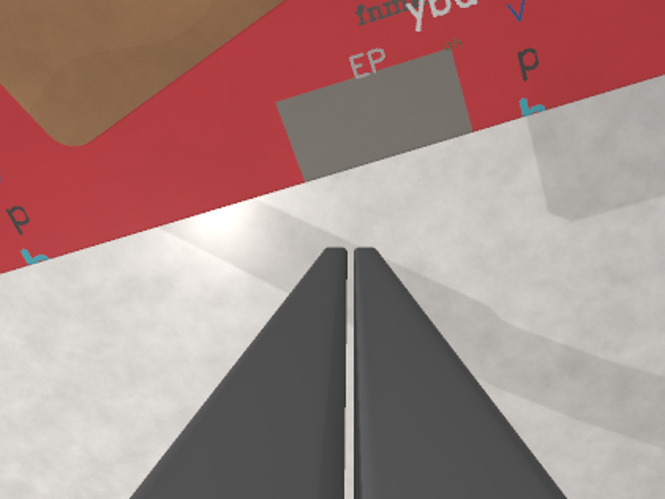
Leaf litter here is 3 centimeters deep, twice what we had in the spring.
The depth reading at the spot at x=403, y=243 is 112 centimeters.
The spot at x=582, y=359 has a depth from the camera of 122 centimeters.
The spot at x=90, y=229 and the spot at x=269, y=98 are 12 centimeters apart.
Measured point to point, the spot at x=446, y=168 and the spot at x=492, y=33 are 71 centimeters apart.
